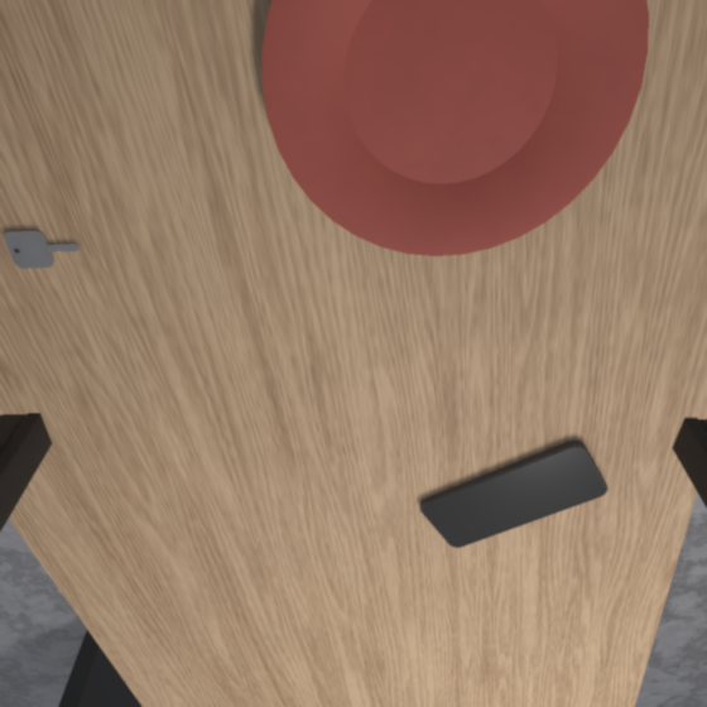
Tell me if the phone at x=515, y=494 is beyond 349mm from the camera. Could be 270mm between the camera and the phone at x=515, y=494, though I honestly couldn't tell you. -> Yep
